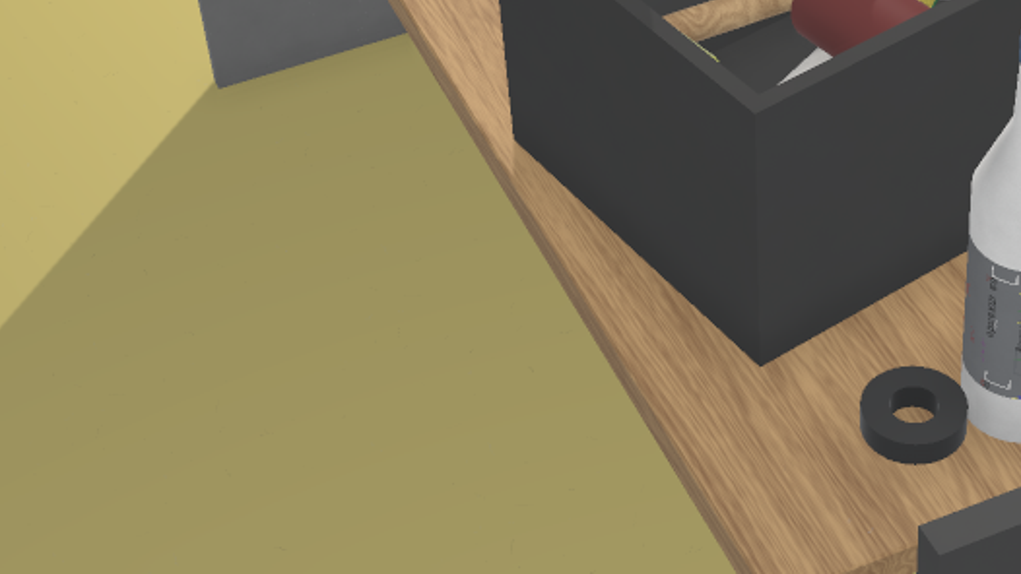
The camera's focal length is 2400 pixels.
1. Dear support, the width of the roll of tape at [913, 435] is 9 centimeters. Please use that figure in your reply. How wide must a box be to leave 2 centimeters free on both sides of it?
13 centimeters.
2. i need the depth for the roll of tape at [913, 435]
202 centimeters.
